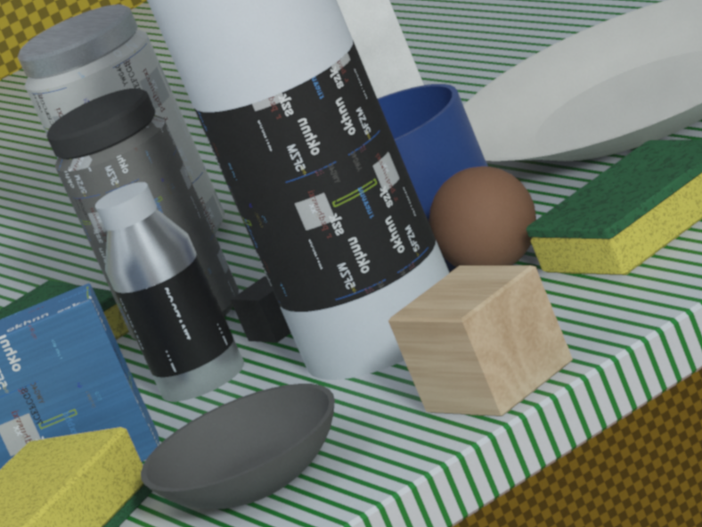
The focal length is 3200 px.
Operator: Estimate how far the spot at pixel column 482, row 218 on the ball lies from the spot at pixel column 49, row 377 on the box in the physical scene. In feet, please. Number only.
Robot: 0.8
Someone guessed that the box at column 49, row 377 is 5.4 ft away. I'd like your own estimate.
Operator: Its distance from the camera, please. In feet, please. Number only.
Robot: 5.3
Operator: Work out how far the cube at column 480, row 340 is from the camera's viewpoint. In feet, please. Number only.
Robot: 4.9
